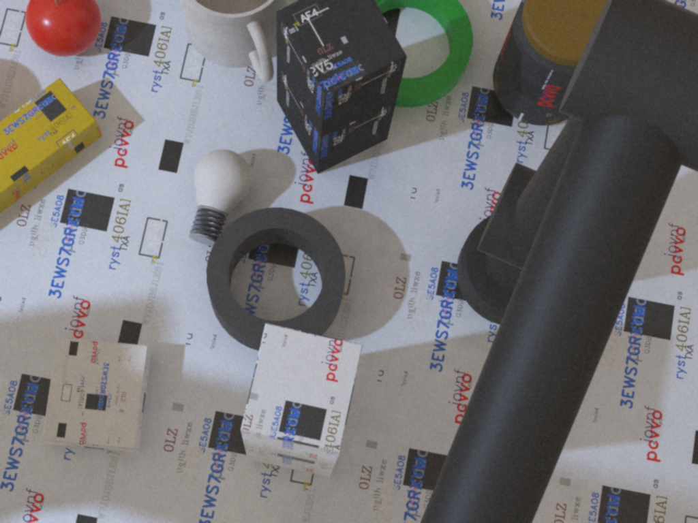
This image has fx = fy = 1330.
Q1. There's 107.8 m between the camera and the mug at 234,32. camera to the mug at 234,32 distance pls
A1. About 107.8 centimetres, going by the photo. Is 107.8 m a typo?

